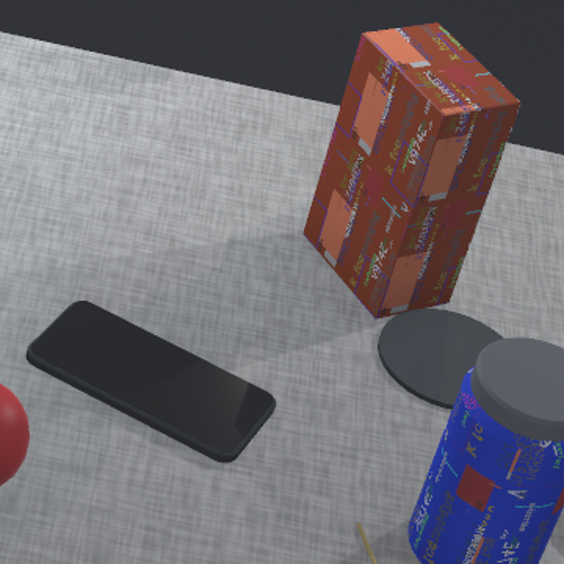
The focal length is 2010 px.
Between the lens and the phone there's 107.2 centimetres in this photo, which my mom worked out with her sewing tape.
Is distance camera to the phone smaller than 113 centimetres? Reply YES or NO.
YES.

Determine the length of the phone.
12.8 centimetres.

